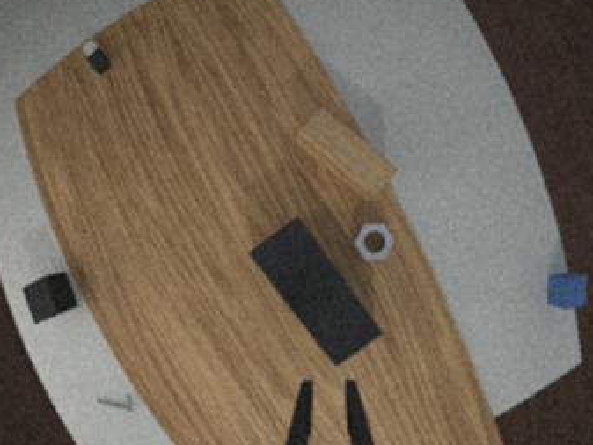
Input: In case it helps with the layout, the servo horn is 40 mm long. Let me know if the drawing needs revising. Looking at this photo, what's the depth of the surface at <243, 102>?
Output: 267 mm
